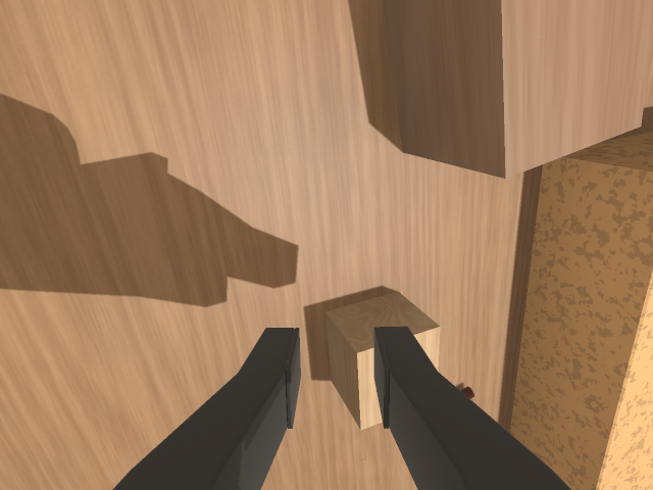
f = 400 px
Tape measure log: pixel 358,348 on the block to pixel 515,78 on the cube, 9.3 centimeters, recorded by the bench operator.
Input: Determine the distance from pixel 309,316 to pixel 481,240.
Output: approximately 8.5 centimeters
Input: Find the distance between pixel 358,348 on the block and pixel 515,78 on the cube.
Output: 9.3 centimeters
